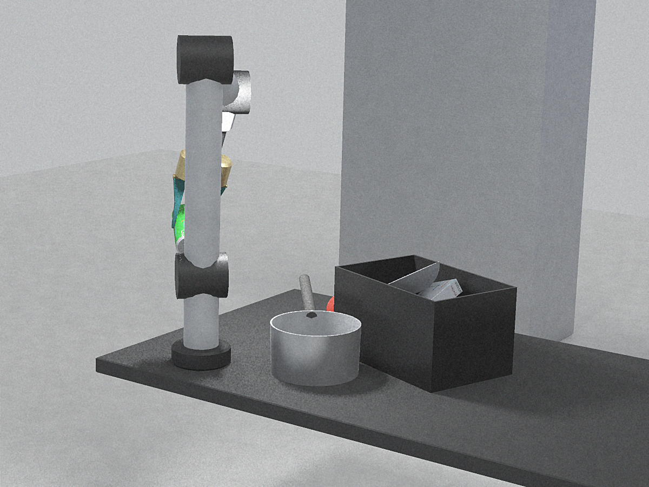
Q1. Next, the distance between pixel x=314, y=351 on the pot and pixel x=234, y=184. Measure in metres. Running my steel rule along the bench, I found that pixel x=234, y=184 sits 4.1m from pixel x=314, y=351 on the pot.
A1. 4.1

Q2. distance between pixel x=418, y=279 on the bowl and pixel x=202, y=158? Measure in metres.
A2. 0.36

